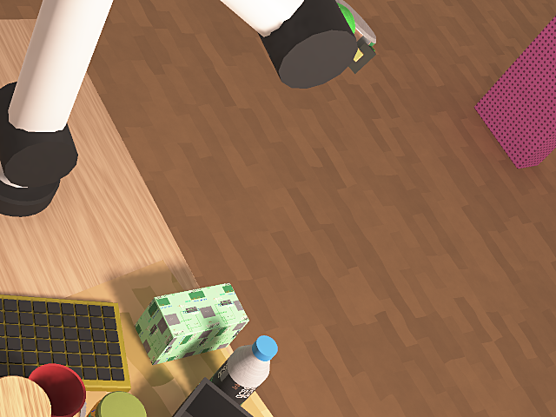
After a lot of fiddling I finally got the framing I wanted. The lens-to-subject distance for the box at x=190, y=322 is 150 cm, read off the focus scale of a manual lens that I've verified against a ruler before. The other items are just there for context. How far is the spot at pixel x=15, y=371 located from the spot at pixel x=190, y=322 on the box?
26 cm
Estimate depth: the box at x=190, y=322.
150 cm
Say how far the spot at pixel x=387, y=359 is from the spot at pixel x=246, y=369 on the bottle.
170 cm
